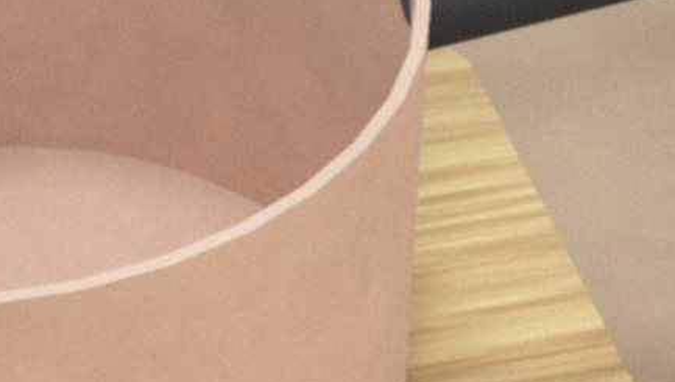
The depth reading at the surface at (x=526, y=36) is 80.6 cm.
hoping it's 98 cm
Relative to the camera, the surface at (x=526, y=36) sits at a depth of 80.6 cm.
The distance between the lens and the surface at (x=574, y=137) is 77 cm.
